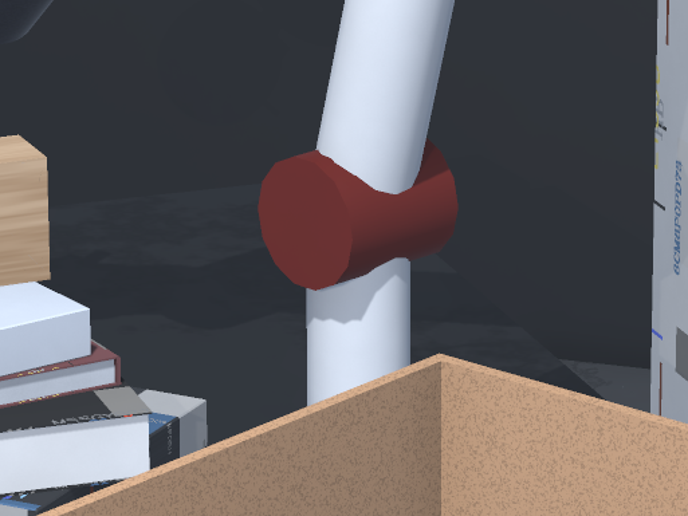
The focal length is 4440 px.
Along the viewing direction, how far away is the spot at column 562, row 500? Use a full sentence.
Relative to the camera, the spot at column 562, row 500 sits at a depth of 2.19 m.
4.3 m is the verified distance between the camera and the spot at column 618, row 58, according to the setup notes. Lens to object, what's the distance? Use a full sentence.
Seen from the camera, the spot at column 618, row 58 lies at a depth of 4.3 m.
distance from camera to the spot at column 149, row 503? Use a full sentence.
The range from the camera to the spot at column 149, row 503 is 2.04 m.
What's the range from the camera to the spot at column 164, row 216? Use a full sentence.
In camera coordinates, the spot at column 164, row 216 has a depth of 2.94 m.
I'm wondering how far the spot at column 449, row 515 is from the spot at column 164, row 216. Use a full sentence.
In the real scene, the spot at column 164, row 216 and the spot at column 449, row 515 are separated by 0.77 m, point to point.
